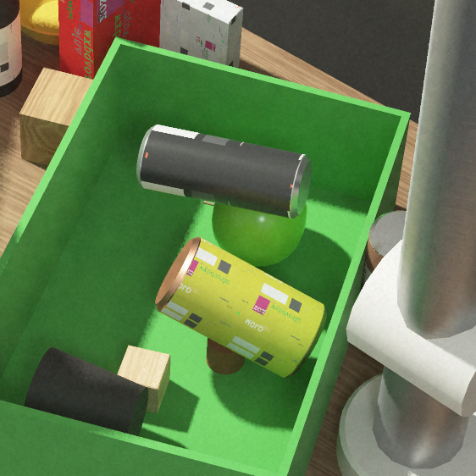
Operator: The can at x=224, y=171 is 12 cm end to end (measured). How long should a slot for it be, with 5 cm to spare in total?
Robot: 17 cm
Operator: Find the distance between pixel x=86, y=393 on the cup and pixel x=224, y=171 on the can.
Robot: 18 cm
